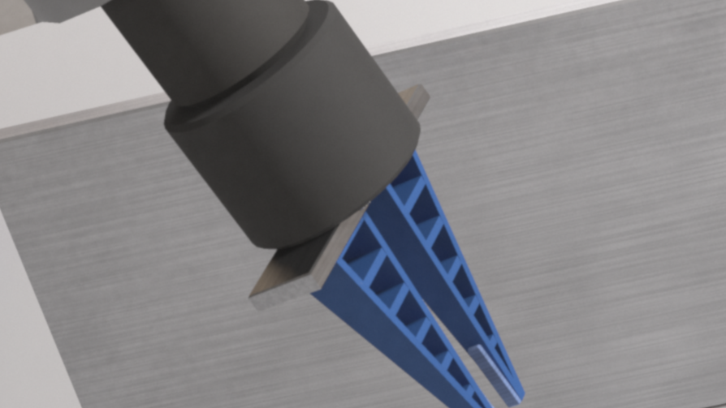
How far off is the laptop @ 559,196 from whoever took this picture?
Close to 832 millimetres.
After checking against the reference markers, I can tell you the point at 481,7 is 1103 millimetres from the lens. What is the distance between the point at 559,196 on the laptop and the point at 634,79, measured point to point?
50 millimetres
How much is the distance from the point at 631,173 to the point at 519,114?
I get 45 millimetres.
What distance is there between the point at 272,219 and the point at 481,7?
Straight line: 510 millimetres.
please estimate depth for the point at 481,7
Based on your figure, 1103 millimetres.
